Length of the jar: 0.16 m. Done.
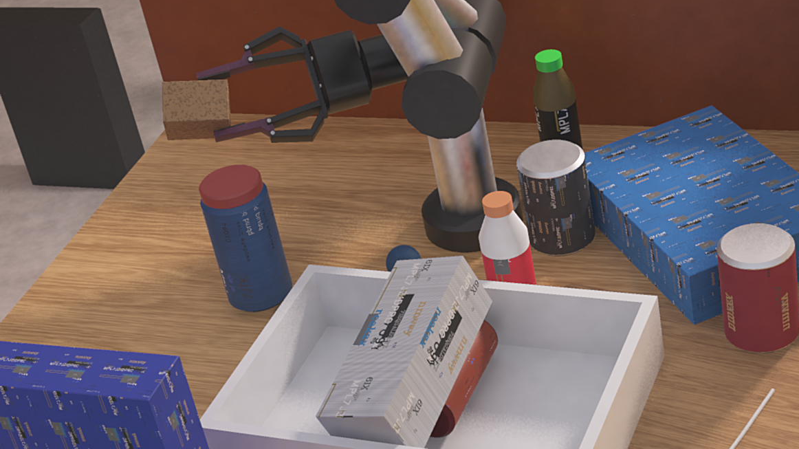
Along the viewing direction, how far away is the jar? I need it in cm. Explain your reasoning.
True span = 16.0 cm (given)
Edges: (225, 166), (265, 309)
Span in pixels = √((265 - 225)² + (309 - 166)²) = 148 px
Focal length ≈ 1650 px
Depth = focal length · true span / span in pixels = 1650 · 16.0 / 148 = 178.4 cm
